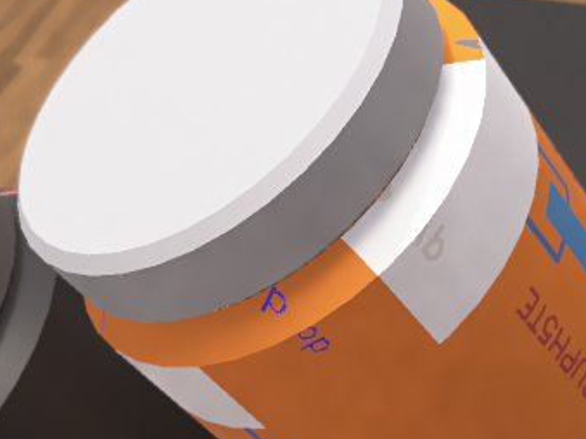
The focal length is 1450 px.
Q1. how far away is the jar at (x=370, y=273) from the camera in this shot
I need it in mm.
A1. 188 mm

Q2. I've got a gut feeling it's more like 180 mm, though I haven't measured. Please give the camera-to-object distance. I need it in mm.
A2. 188 mm

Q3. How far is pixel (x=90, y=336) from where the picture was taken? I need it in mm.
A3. 256 mm

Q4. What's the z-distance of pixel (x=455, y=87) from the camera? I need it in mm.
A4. 198 mm

